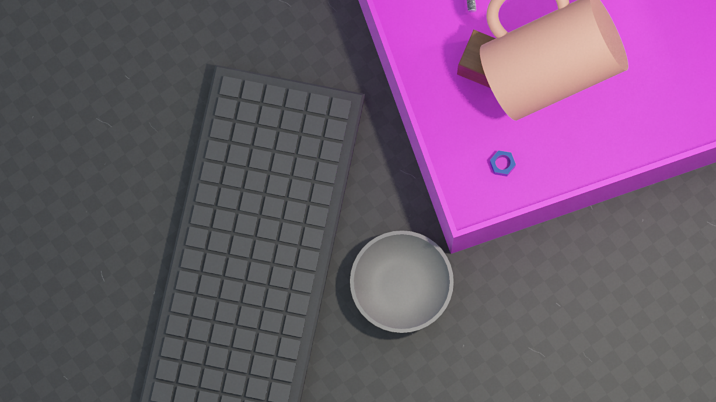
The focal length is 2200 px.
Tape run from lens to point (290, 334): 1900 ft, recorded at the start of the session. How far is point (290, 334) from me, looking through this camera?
It looks closer to 6 ft, so I'd double-check that 1900 ft.
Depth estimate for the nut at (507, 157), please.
6.1 ft
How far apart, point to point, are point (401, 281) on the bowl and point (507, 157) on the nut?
0.5 ft
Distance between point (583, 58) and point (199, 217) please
1.1 ft
